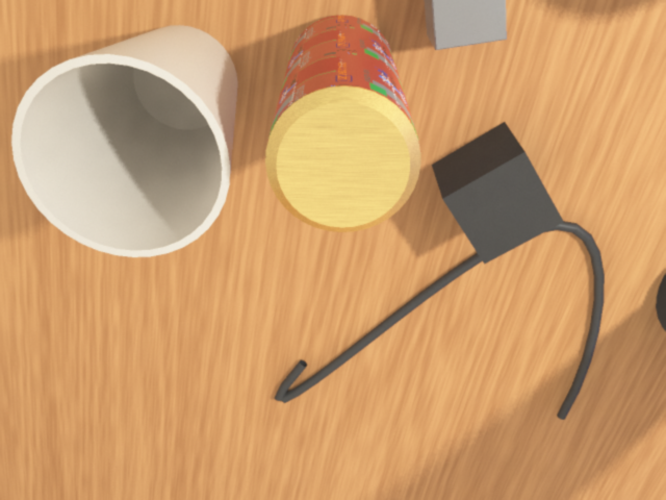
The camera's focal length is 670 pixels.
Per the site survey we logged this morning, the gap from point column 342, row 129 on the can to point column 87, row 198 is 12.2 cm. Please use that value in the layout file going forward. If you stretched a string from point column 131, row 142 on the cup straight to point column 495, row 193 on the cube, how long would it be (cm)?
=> 17.9 cm
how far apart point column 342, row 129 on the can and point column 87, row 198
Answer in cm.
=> 12.2 cm
